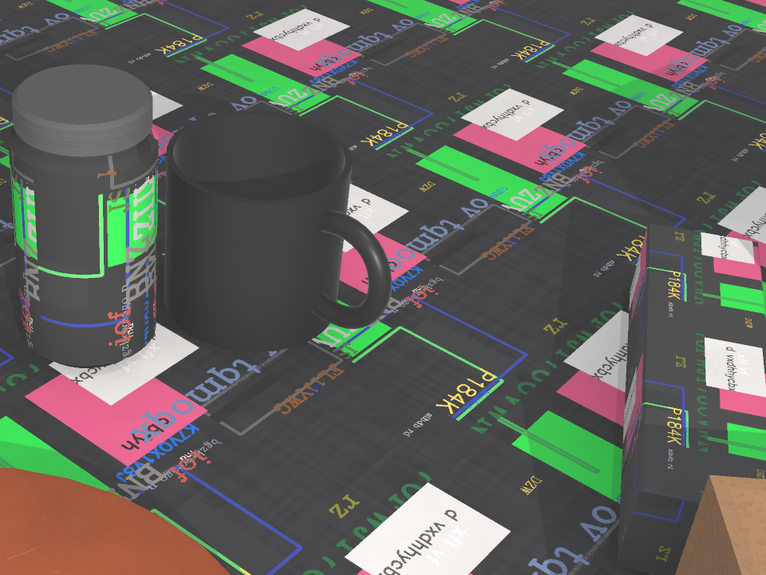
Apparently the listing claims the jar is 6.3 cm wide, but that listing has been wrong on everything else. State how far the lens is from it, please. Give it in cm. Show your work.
Actual size ≈ 5.9 cm
Endpoints: (13, 216), (156, 216)
Apparent size = 156 - 13 = 143 px
Focal length ≈ 1320 px
Distance from the camera = focal length × actual size / apparent size = 1320 × 5.9 / 143 = 54.5 cm
